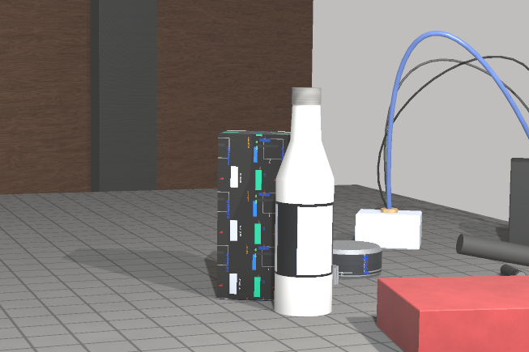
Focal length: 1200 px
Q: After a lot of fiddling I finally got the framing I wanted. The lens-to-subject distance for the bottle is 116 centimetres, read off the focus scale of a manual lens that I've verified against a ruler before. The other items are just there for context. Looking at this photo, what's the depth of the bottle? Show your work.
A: Distance ≈ 116.0 cm (given)
No estimate is needed, so the answer is 116.0 cm.
